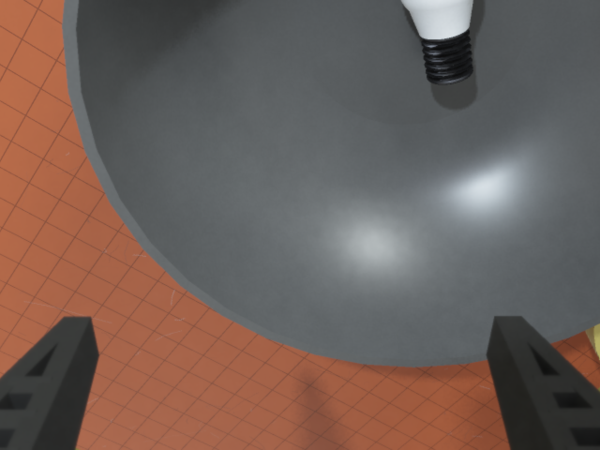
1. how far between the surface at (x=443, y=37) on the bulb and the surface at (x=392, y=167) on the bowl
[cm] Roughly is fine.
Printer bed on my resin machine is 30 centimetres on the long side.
5 centimetres
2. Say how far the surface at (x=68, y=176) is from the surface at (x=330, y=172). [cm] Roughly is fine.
9 centimetres
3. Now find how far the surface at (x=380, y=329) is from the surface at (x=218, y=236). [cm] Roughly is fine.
6 centimetres
